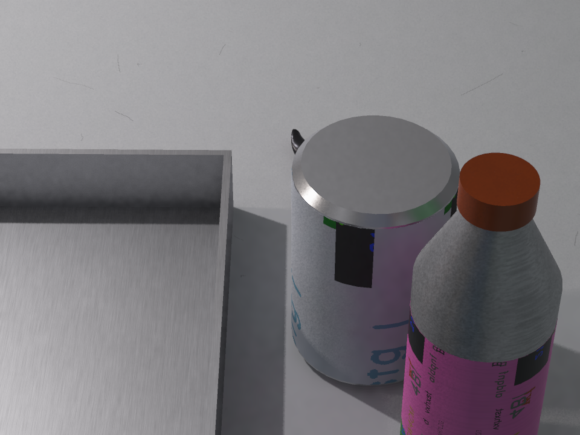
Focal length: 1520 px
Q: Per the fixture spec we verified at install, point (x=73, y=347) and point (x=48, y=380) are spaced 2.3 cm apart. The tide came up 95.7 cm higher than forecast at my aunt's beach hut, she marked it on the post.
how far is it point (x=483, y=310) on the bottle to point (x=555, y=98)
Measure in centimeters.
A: I get 32.3 centimeters.
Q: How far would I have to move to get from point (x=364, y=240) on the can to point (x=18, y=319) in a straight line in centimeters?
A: Straight line: 19.3 centimeters.
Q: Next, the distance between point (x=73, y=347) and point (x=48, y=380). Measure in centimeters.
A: It comes to 2.3 centimeters.
